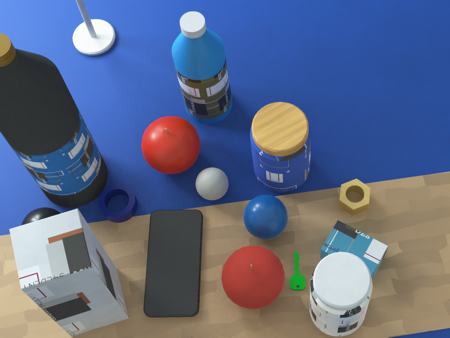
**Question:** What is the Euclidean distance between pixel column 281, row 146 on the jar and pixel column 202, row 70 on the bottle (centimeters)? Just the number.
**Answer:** 13.9

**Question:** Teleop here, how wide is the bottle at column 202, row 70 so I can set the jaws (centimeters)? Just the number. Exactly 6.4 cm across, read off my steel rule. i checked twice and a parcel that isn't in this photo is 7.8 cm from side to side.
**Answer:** 6.4

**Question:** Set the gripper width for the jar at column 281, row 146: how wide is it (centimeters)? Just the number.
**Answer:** 7.2

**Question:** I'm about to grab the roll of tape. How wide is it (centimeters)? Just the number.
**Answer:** 4.7

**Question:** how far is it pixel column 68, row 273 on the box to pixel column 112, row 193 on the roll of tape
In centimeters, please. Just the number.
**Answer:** 25.4

